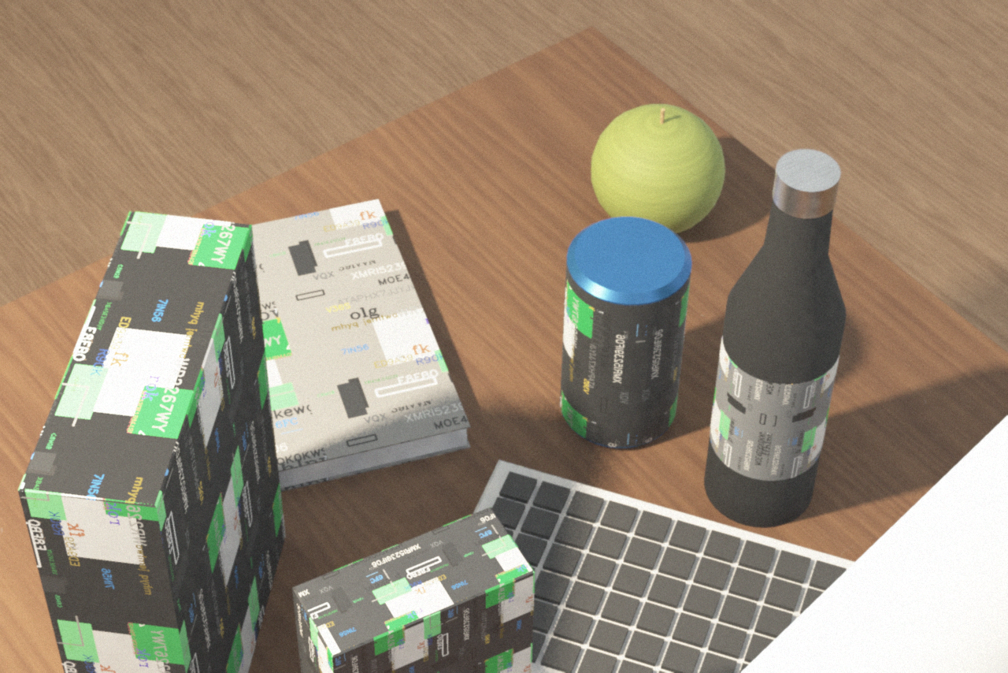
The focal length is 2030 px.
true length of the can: 5.2 in.
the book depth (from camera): 45.7 in.
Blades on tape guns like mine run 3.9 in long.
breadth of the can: 2.6 in.
